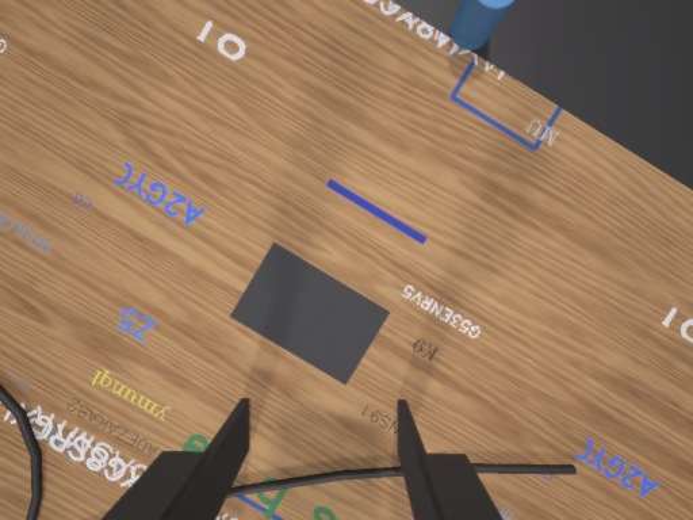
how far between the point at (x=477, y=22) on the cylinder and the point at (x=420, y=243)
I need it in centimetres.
My estimate is 8.8cm.

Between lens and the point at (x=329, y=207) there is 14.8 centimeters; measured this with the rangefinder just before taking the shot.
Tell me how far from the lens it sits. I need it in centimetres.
14.8cm from the camera.

